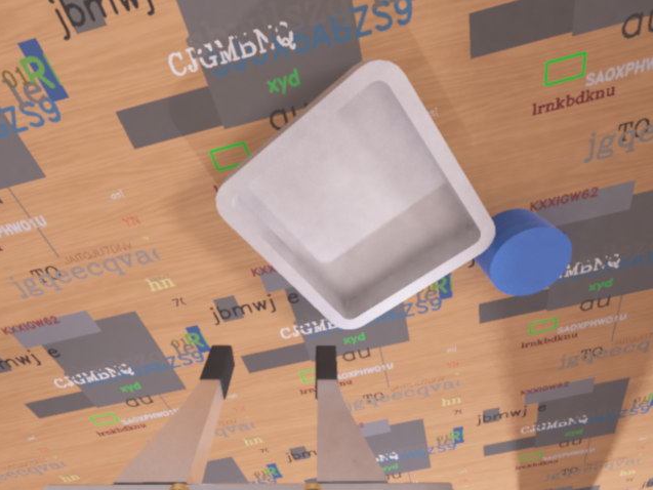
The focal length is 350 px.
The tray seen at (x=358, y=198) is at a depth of 7.9 inches.
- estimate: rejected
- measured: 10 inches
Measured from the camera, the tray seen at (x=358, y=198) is 10 inches away.
